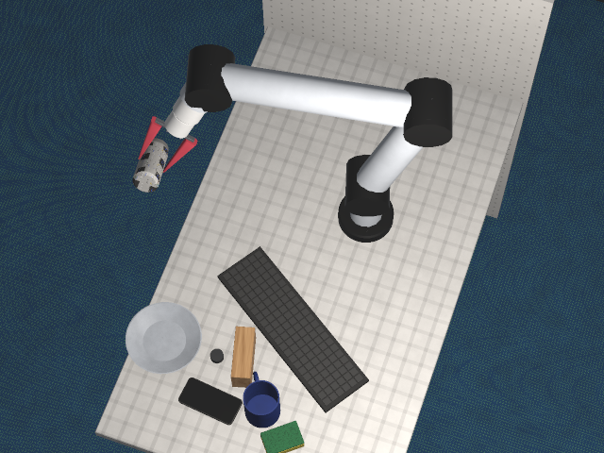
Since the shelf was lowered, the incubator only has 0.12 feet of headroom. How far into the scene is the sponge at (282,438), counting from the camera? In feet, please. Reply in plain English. The camera sees the sponge at (282,438) at a depth of 11 feet.
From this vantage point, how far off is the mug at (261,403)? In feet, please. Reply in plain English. The camera sees the mug at (261,403) at a depth of 11 feet.
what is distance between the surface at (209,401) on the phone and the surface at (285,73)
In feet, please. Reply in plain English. A string stretched from the surface at (209,401) on the phone to the surface at (285,73) would measure 3 feet.
